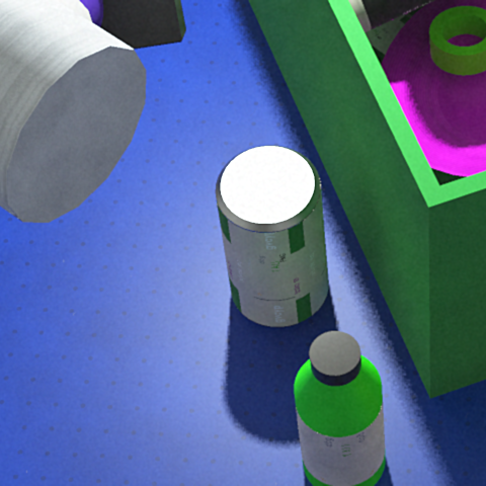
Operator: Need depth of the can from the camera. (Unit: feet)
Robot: 4.2 feet
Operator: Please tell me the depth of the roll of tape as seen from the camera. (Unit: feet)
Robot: 4.7 feet
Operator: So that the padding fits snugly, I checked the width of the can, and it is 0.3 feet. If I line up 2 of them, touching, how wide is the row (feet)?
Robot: 0.6 feet
